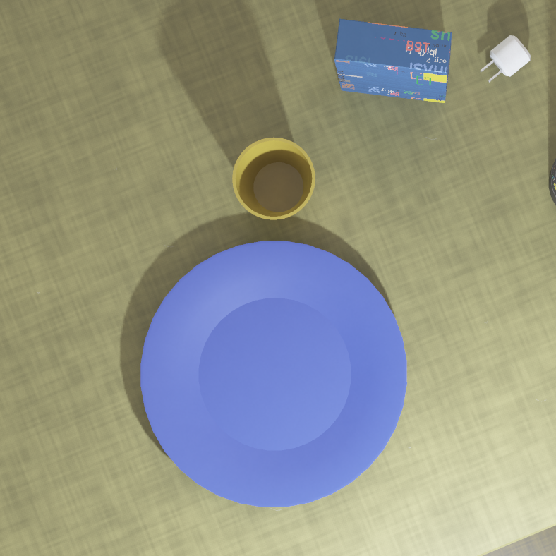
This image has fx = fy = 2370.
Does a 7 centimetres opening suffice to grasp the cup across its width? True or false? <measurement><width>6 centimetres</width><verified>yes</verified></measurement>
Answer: true
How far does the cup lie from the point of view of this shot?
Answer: 178 centimetres
